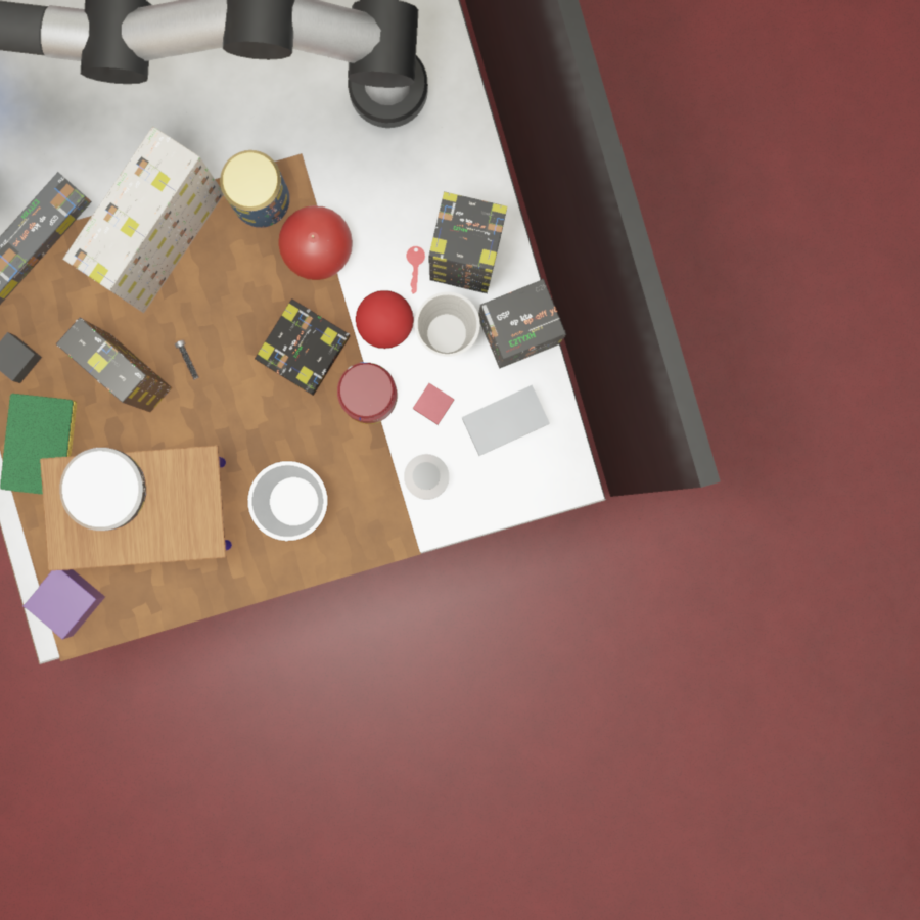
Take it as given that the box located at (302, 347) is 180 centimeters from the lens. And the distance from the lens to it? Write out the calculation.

Depth = 180.0 cm (given)
So the depth is 180.0 cm.
